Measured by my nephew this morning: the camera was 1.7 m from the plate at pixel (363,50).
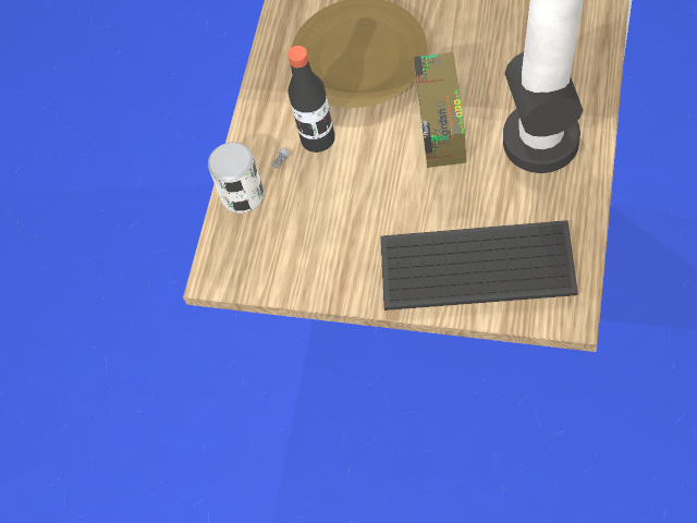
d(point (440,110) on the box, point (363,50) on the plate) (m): 0.21
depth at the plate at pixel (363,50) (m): 1.7
